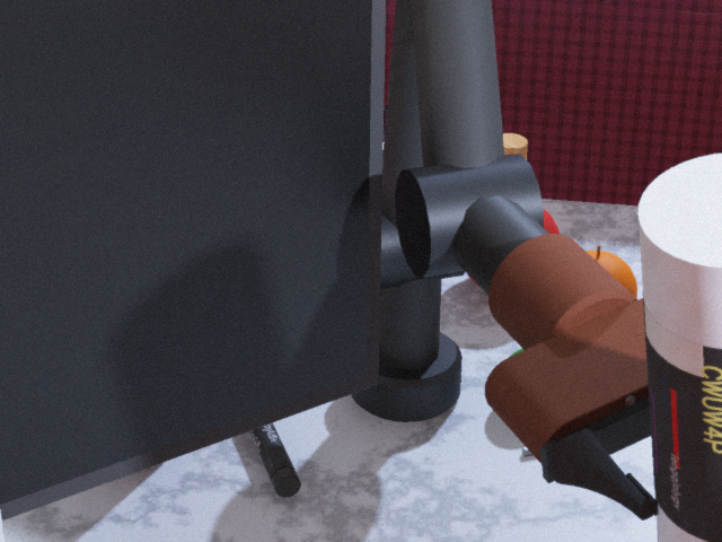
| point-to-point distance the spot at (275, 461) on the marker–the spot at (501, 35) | 27 inches |
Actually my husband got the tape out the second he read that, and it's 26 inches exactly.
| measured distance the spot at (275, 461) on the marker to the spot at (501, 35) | 26 inches |
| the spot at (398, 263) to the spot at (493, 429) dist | 5 inches |
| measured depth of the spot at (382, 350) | 48 inches |
